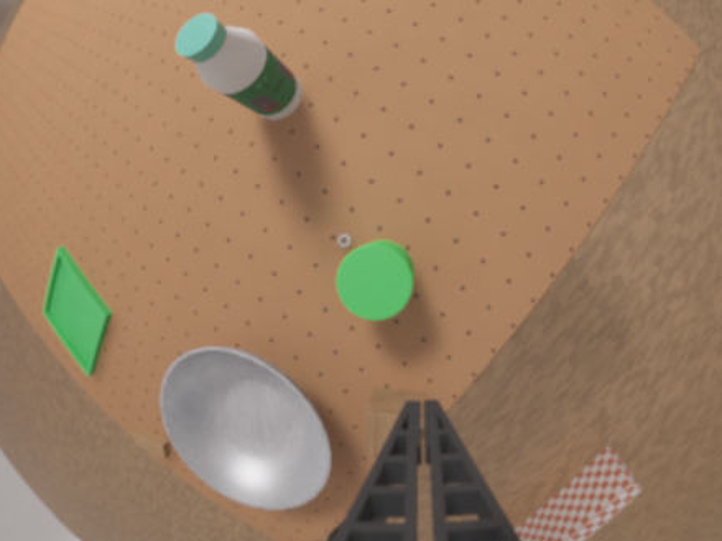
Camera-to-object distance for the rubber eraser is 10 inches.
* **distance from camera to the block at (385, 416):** 10.6 inches.
